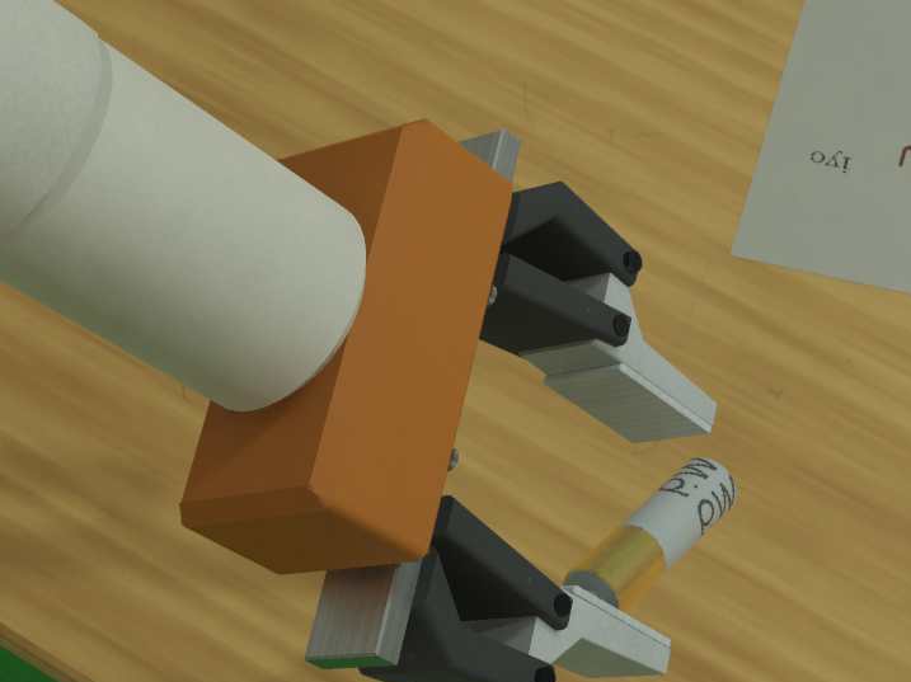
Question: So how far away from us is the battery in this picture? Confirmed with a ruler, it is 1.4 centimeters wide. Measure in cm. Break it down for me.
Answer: Actual size = 1.4 cm (as stated)
Opposite edges: (631, 514), (676, 560)
Apparent size = sqrt((676 - 631)^2 + (560 - 514)^2) = 64 px
Focal length: about 2140 px
Depth = focal length * actual size / apparent size = 2140 * 1.4 / 64 = 46.8 cm
